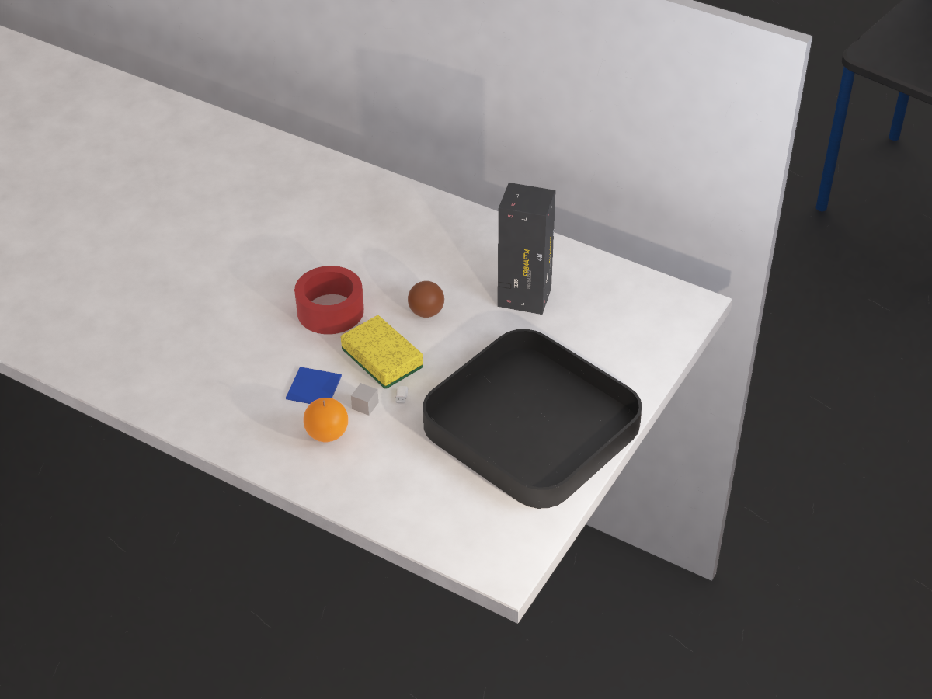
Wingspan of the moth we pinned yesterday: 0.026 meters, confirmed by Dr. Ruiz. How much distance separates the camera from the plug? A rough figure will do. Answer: about 2.2 meters
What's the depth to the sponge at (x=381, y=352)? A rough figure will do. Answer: about 2.3 meters
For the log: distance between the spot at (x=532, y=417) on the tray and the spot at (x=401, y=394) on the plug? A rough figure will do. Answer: about 0.2 meters
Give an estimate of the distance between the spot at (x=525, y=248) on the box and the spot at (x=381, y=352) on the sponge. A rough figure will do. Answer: about 0.3 meters
